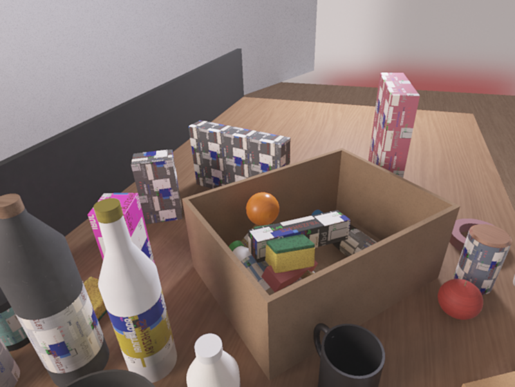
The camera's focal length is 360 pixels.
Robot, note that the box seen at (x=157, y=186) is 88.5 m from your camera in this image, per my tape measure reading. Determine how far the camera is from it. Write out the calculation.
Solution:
88.5 m can't be right, so I'll go by the picture.
Physical size ~ 17.6 cm
Edges: (150, 152), (162, 221)
Size in pixels = sqrt((162 - 150)**2 + (221 - 152)**2) = 70 px
Distance = focal length * physical size / size in pixels = 360 * 17.6 / 70 = 90.5 cm
